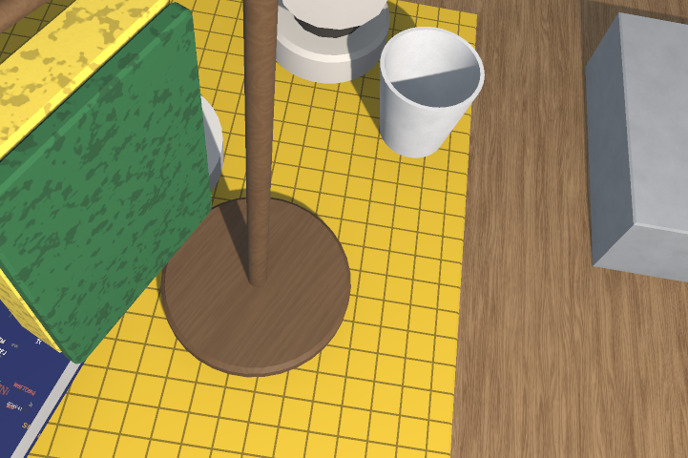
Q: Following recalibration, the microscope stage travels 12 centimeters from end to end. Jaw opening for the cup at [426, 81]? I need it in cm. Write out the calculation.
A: Depth ~ 53.0 cm
Edges: (380, 92), (478, 92)
Span in the image = 478 - 380 = 98 px
Focal length ~ 750 px
Actual span = depth * span in the image / focal length = 53.0 * 98 / 750 = 6.9 cm
